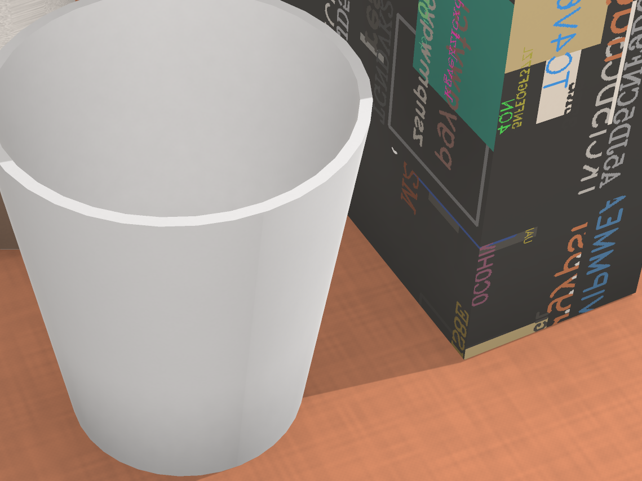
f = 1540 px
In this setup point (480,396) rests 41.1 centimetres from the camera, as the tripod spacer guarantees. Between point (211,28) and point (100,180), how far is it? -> 5 centimetres.
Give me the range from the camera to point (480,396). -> 41.1 centimetres.
